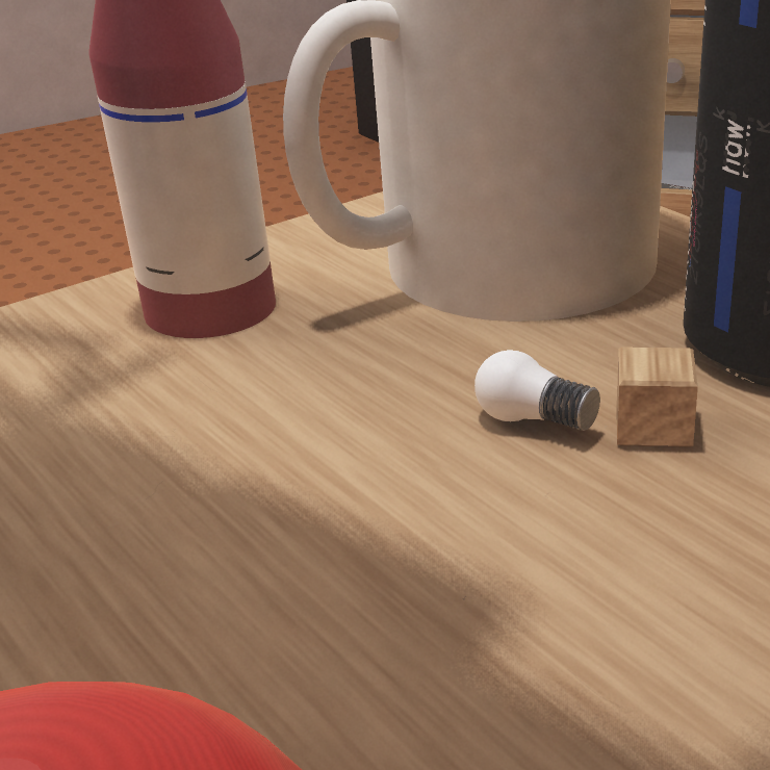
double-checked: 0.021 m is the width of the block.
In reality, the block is 0.021 m wide.
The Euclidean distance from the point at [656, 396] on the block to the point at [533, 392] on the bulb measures 0.034 m.
